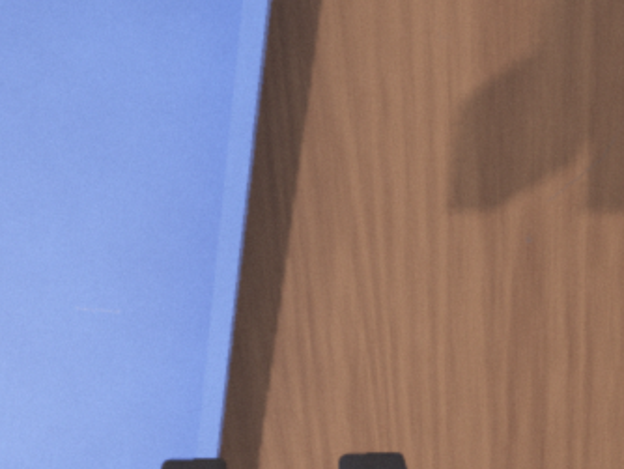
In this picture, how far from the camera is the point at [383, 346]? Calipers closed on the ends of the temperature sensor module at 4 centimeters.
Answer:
18.5 centimeters
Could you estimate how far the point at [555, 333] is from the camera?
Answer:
18.5 centimeters
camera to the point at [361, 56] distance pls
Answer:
16.5 centimeters
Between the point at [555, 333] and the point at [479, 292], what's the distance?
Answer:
2.3 centimeters
